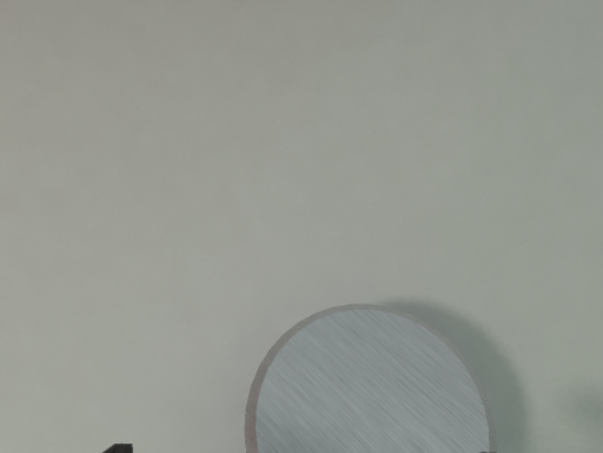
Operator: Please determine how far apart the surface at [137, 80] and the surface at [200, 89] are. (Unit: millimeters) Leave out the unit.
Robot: 41
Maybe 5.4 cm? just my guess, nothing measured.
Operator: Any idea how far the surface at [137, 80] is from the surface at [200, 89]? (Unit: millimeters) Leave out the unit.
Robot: 41
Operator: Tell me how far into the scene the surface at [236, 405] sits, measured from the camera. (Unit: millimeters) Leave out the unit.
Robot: 192
